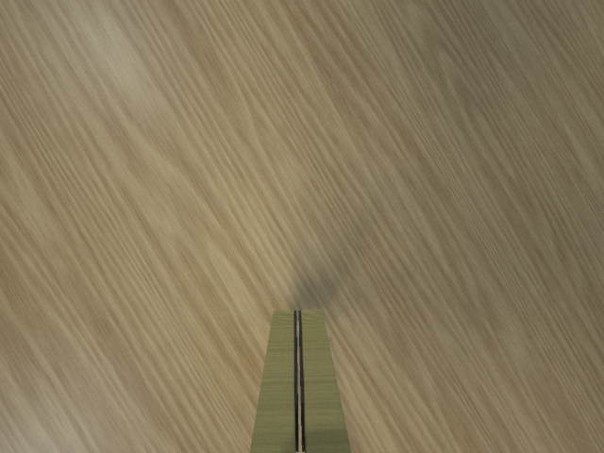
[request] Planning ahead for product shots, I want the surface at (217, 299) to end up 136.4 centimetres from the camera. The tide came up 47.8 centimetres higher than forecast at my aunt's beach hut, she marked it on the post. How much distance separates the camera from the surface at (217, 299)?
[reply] 12 centimetres
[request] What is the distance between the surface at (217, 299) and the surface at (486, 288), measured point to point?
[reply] 11 centimetres
